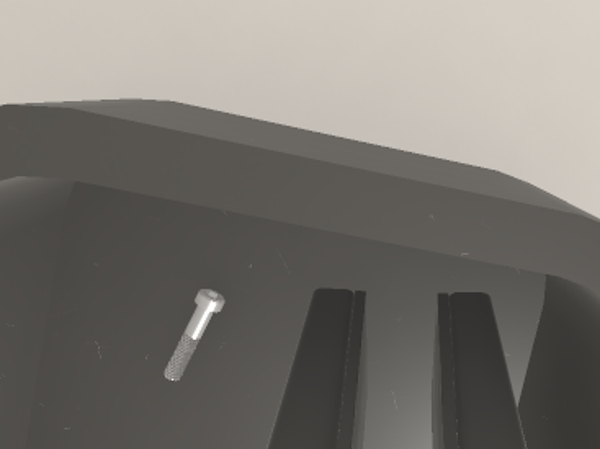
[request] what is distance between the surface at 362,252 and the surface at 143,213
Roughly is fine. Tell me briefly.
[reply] Roughly 4 centimeters.
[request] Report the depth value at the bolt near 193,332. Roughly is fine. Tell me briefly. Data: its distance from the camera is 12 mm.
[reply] I think there's been a mix-up: it looks like 12 centimeters, not 12 mm.
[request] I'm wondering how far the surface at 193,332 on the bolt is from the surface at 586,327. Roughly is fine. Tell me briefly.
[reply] Close to 6 centimeters.
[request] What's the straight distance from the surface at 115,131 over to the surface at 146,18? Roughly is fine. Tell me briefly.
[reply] I'd say 5 centimeters.
